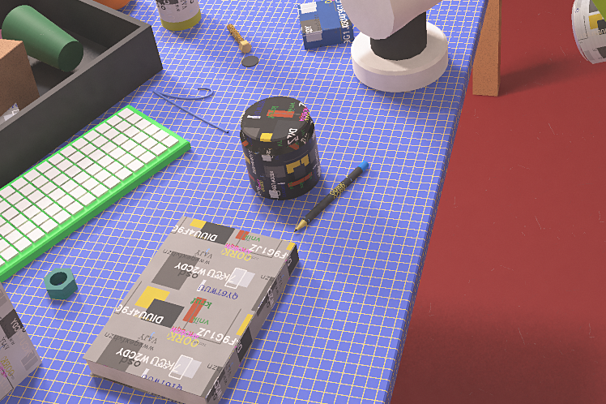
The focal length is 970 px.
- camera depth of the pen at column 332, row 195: 1142mm
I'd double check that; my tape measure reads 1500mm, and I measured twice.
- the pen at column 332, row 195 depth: 1500mm
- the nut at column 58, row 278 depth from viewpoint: 1449mm
